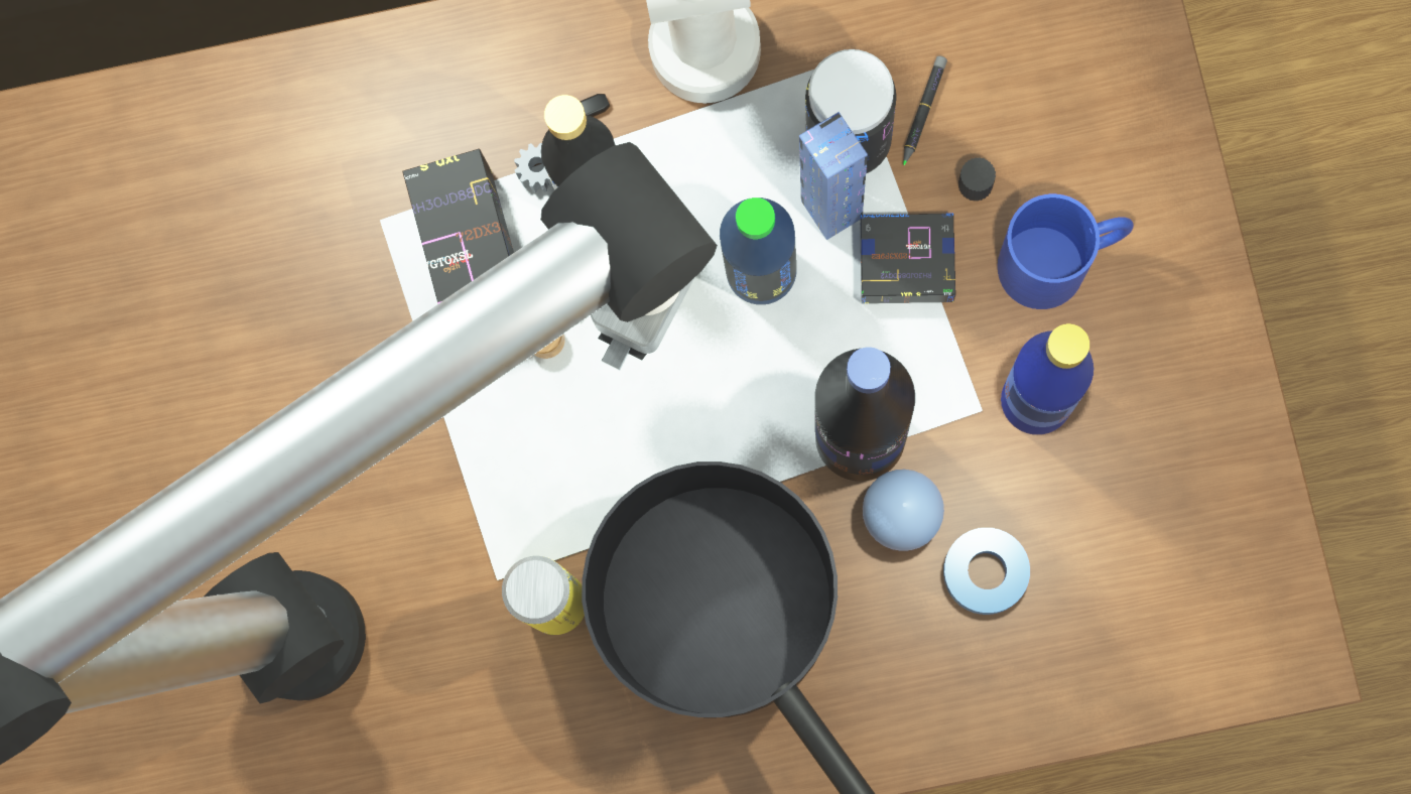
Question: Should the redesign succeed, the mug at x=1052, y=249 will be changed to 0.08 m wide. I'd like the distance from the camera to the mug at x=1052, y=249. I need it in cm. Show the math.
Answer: Physical span: about 9.8 cm
Opposite edges: (1008, 293), (1086, 207)
Apparent span = sqrt((1086 - 1008)^2 + (293 - 207)^2) = 116 px
Focal length: about 2100 px
Distance from the camera = focal length * physical span / apparent span = 2100 * 9.8 / 116 = 177.4 cm
